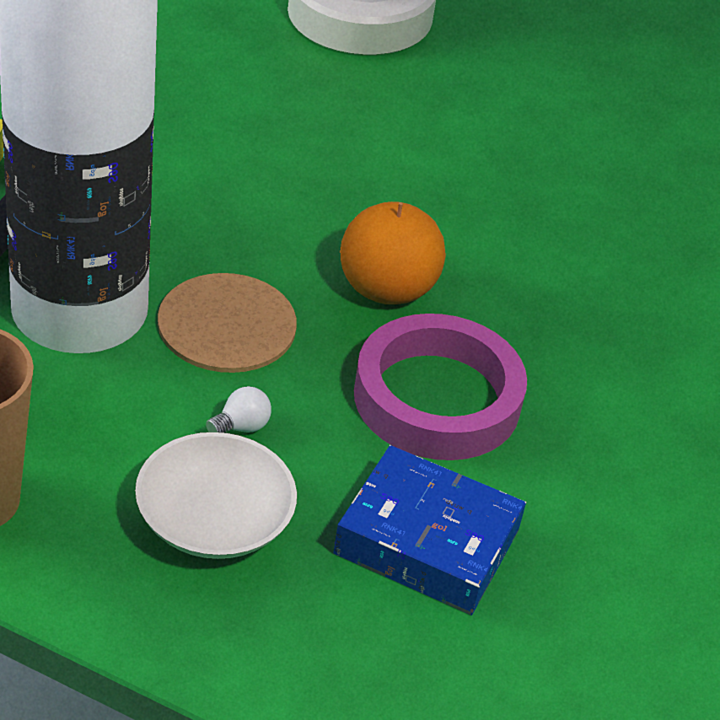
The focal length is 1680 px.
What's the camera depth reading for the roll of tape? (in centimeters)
approximately 98.3 centimetres
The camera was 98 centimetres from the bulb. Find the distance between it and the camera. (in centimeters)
98 centimetres
